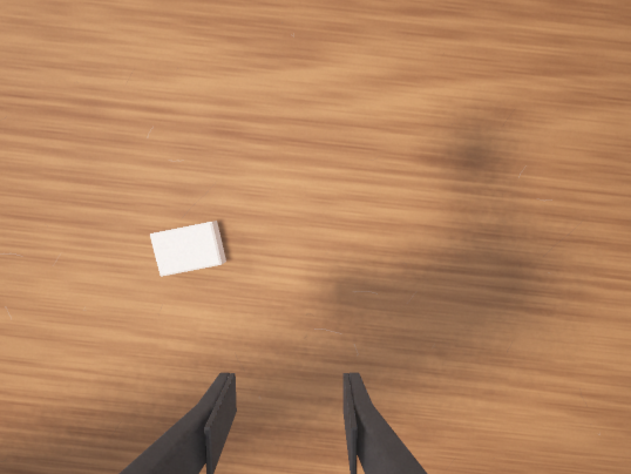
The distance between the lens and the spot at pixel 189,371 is 26cm.
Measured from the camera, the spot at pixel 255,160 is 25cm away.
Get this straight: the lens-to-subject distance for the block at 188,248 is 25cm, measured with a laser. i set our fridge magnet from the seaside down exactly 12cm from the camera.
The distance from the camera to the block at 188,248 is 25cm.
